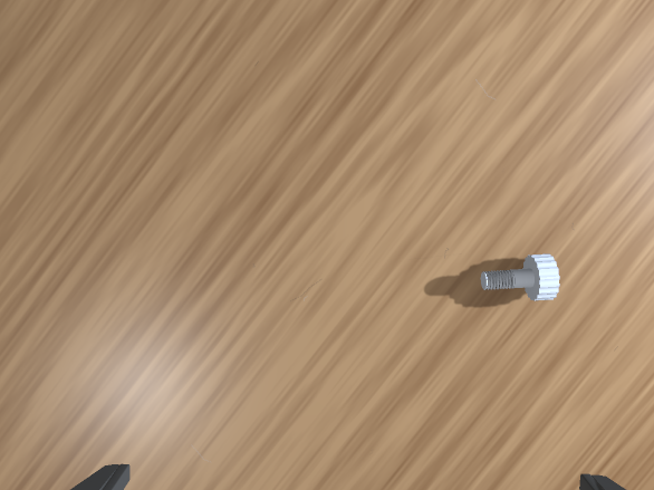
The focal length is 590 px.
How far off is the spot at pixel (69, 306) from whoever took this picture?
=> 31 cm
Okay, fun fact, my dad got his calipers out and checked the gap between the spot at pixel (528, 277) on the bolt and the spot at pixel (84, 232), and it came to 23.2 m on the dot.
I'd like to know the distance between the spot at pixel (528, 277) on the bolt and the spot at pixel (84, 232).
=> About 23.2 cm, going by the photo. Is 23.2 m a typo?
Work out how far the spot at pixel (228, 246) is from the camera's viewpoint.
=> 31 cm
